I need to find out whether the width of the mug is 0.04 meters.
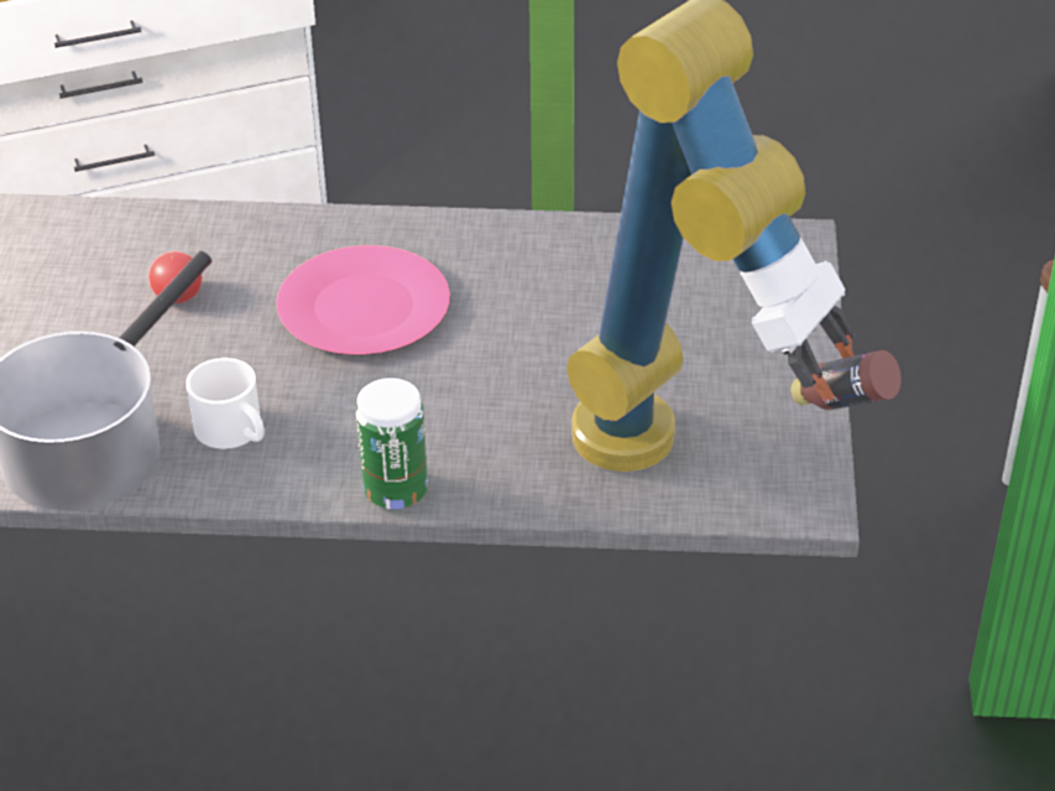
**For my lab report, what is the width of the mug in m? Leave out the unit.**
0.08

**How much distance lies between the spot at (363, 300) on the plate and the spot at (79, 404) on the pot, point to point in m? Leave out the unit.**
0.4

